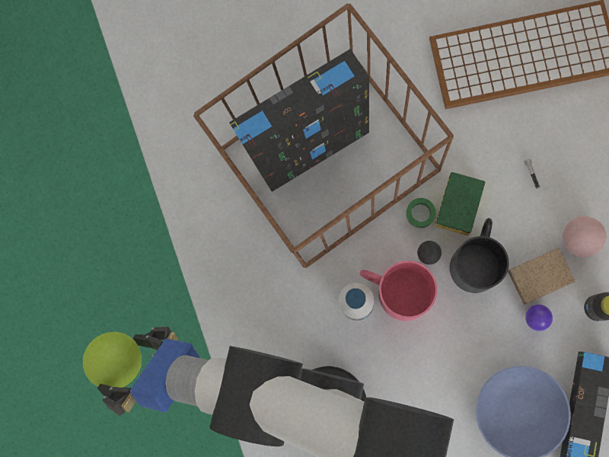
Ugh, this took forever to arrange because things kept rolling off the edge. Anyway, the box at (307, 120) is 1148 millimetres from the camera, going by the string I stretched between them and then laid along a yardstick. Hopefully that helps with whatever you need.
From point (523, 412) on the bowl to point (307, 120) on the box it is 596 millimetres.
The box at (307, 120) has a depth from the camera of 1148 millimetres.
